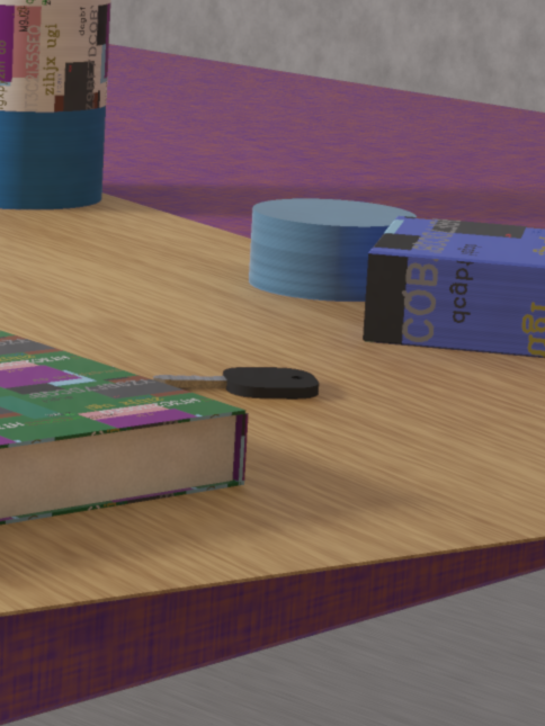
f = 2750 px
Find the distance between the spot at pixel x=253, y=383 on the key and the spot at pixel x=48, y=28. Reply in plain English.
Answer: The Euclidean distance from the spot at pixel x=253, y=383 on the key to the spot at pixel x=48, y=28 measures 33.1 centimeters.
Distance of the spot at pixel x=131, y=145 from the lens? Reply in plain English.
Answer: The spot at pixel x=131, y=145 is at a depth of 132 centimeters.
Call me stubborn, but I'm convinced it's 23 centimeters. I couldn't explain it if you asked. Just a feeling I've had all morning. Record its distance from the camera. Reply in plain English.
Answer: The depth of the spot at pixel x=131, y=145 is 132 centimeters.
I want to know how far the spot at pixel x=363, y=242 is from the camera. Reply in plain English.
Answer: The spot at pixel x=363, y=242 is at a depth of 95.9 centimeters.
